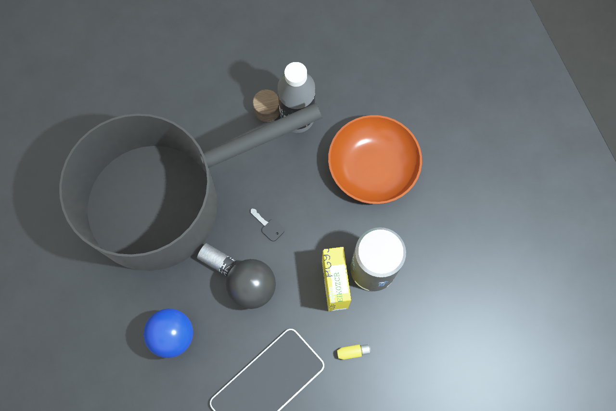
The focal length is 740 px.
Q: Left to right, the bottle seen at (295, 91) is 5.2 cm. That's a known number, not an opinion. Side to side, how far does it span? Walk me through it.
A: True size: about 5.2 cm (from the question)
Answer: 5.2 cm
